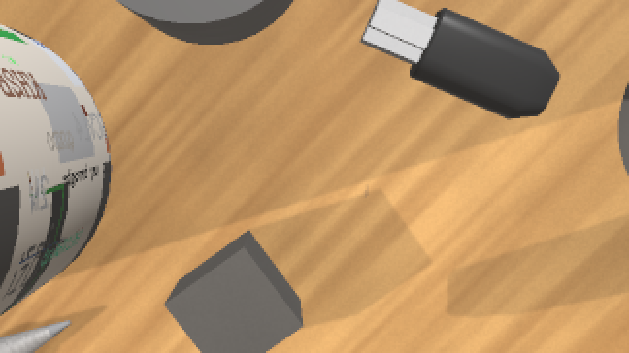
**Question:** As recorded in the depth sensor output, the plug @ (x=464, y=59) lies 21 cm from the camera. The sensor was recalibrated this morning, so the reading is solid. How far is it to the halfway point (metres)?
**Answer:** 0.105m.

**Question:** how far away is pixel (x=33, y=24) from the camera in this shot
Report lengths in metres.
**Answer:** Approx. 0.217m.

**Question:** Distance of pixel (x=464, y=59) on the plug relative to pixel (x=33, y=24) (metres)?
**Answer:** Approx. 0.142m.

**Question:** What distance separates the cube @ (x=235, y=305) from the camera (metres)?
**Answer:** Approx. 0.198m.

